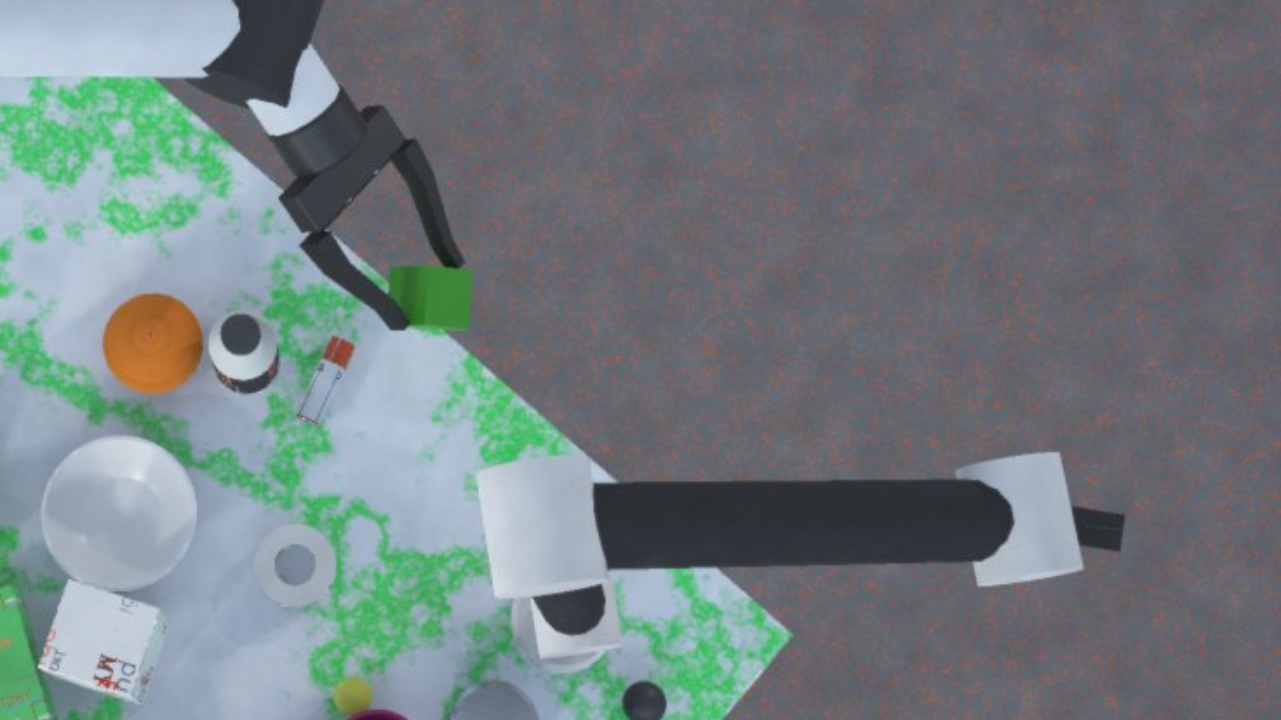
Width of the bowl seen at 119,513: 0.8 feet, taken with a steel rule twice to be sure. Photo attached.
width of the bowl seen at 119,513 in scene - 0.8 feet
